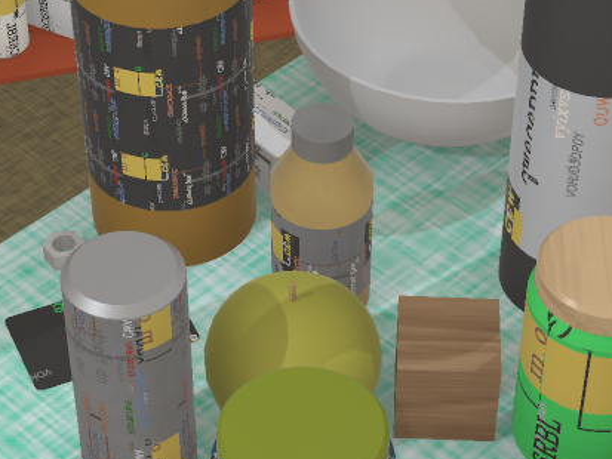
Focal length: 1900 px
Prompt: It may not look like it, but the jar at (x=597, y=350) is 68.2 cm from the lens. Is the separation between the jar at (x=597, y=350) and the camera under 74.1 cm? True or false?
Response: True

